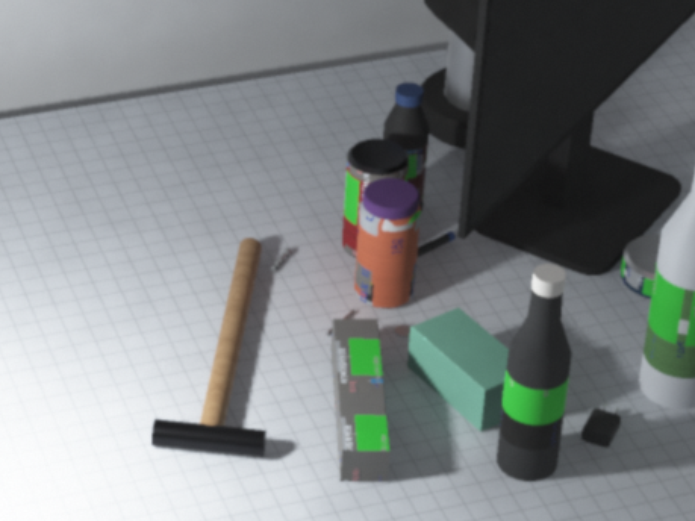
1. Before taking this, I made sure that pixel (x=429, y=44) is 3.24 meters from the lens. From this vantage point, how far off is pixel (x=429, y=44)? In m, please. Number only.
3.24
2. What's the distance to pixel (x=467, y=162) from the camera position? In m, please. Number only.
2.59
